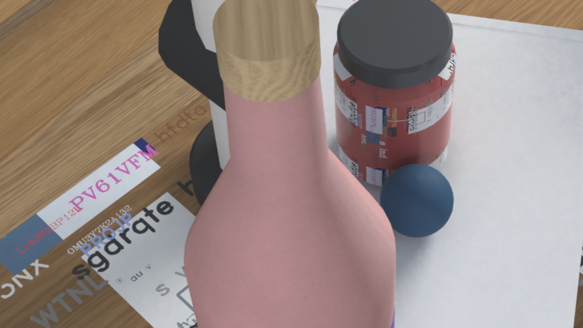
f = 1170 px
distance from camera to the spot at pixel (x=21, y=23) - 2.26 m
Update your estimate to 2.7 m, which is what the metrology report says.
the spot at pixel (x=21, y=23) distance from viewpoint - 2.7 m
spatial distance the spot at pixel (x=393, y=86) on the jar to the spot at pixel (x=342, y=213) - 0.27 m
